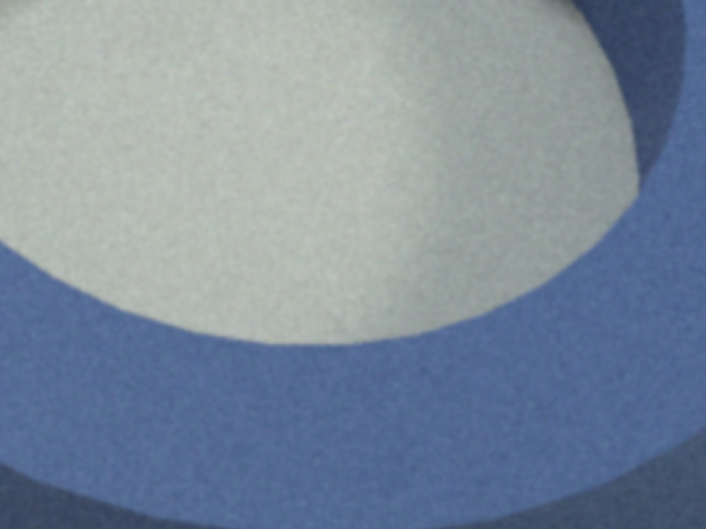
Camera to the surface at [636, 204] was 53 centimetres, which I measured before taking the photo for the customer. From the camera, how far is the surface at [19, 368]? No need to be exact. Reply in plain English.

The distance between the lens and the surface at [19, 368] is 51 centimetres.

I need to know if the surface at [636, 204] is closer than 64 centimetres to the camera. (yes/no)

Yes.

